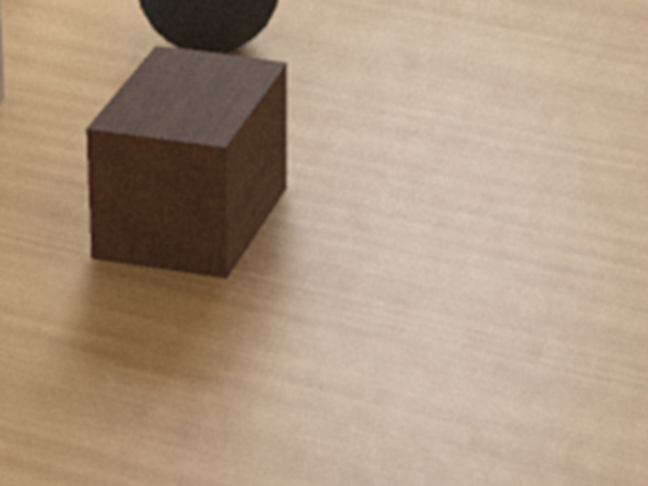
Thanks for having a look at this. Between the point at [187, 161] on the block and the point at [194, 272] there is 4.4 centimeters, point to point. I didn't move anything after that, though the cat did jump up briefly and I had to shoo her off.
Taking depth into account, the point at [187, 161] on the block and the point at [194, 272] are 4.4 centimeters apart.
